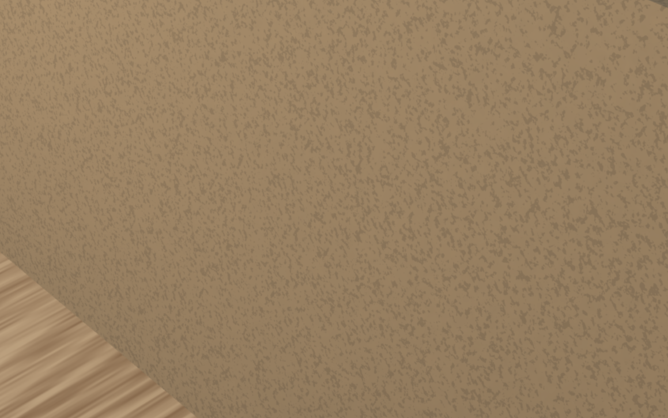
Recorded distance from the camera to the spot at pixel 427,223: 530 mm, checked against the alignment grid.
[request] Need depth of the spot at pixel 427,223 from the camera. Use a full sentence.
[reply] The camera is separated from the spot at pixel 427,223 by 530 mm.
